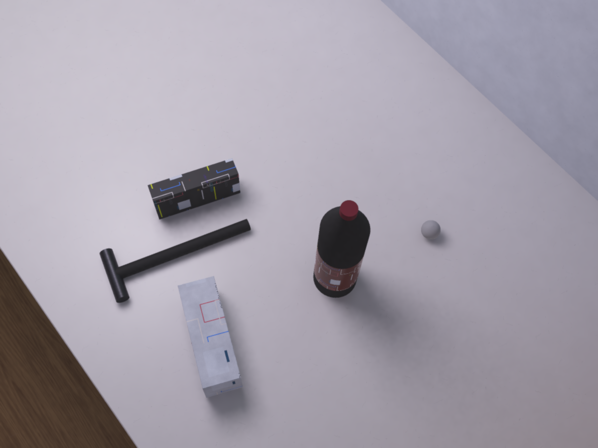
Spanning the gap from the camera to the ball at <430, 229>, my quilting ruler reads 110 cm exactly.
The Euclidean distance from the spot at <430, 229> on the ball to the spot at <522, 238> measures 15 cm.
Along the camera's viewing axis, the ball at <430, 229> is 110 cm out.
